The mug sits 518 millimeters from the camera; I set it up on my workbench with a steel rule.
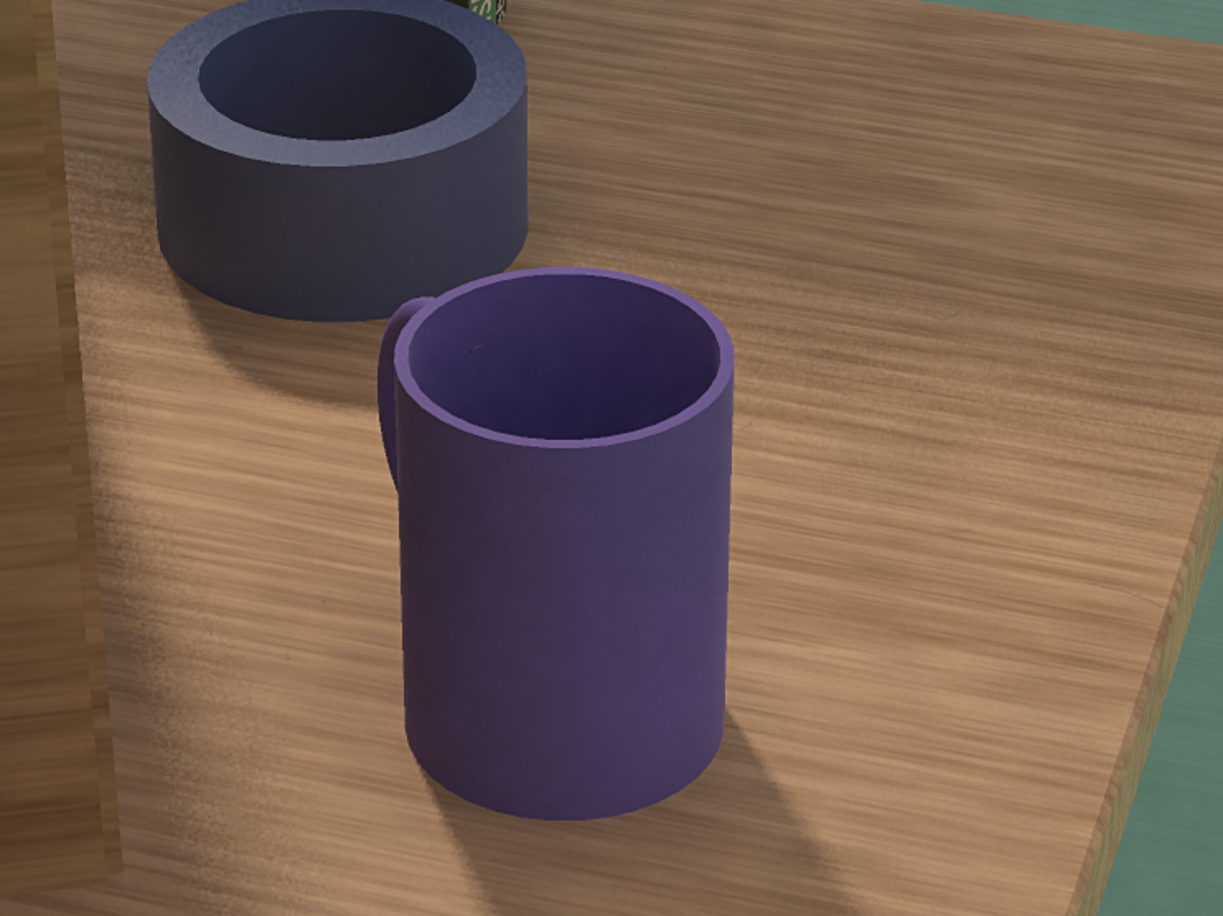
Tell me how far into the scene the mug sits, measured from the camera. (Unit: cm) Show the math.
Depth ≈ 51.8 cm, as given
Answer: 51.8 cm
